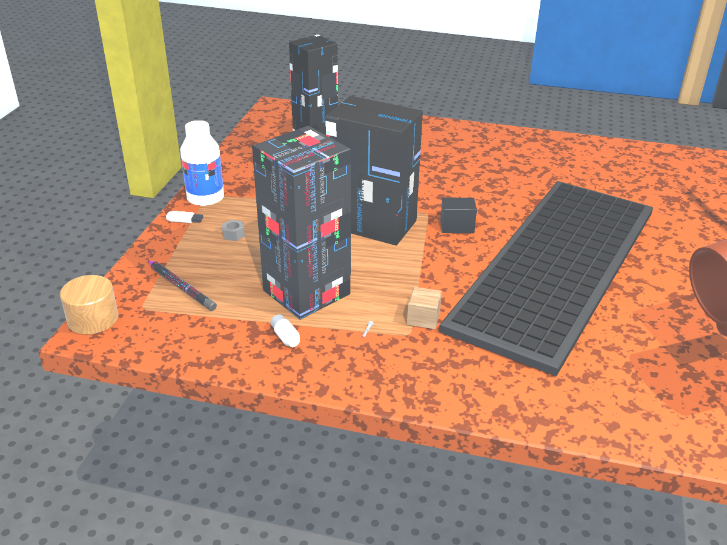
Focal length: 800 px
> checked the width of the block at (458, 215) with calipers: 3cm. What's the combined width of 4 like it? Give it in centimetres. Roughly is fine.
12cm
